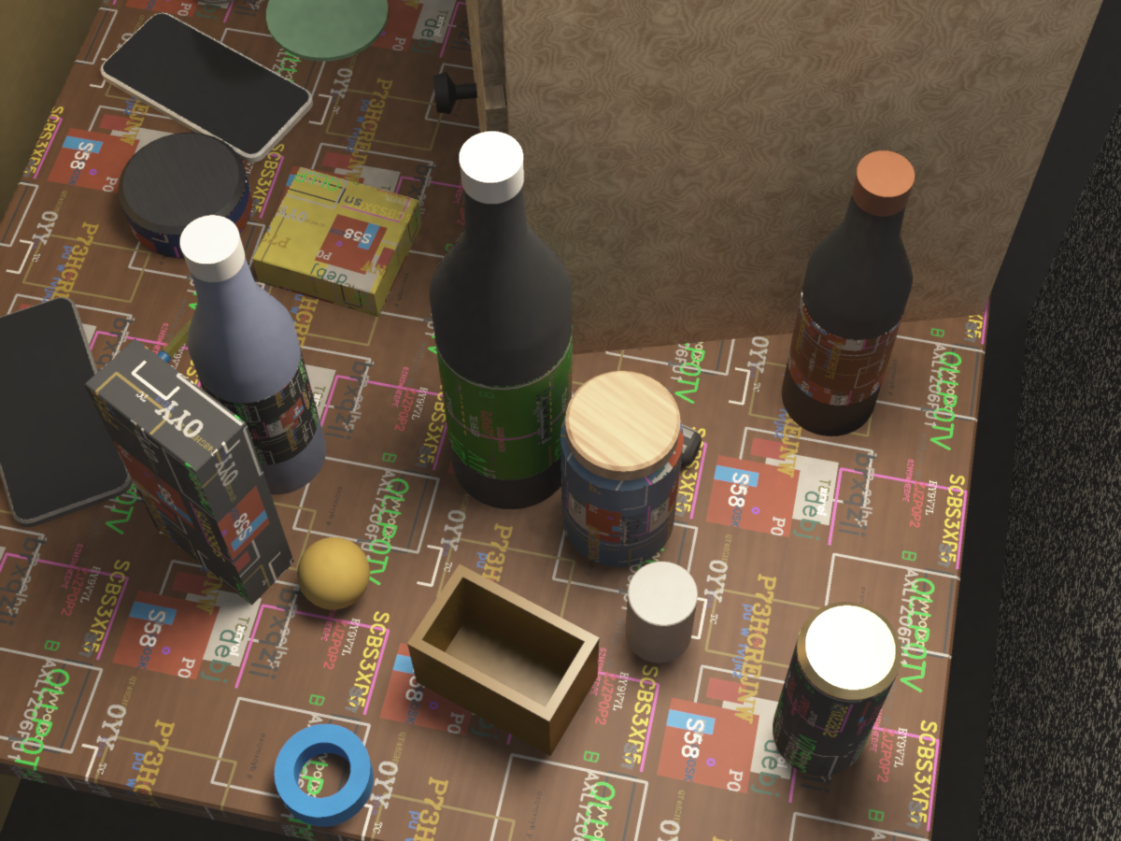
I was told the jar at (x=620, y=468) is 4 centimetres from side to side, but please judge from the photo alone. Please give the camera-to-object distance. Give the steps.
Real size ≈ 6.6 cm
Edge pixels: (561, 469), (679, 469)
Size in pixels = 679 - 561 = 118 px
Focal length ≈ 1700 px
Distance from the camera = focal length · real size / size in pixels = 1700 · 6.6 / 118 = 95.1 cm
